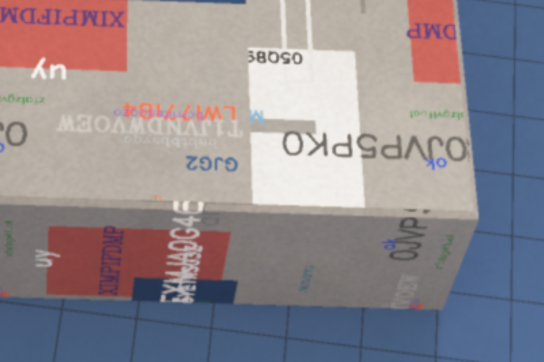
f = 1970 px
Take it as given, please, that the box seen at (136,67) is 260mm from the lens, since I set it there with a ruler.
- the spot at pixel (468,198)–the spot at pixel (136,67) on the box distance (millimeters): 47
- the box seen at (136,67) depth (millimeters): 260
